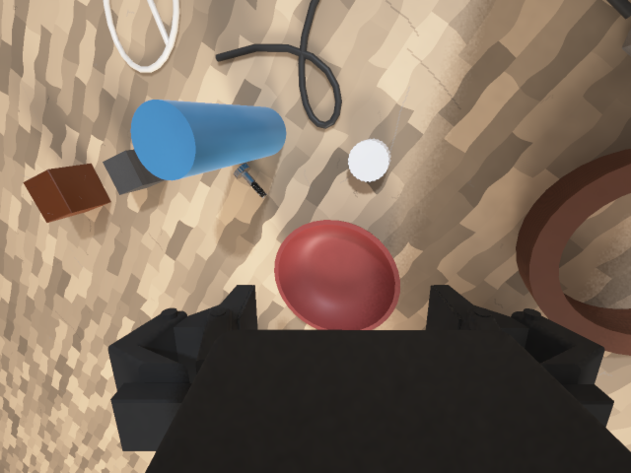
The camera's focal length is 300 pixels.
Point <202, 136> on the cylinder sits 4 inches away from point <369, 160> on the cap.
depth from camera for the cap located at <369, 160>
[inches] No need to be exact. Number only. 8
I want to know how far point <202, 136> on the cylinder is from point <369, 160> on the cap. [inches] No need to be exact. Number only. 4
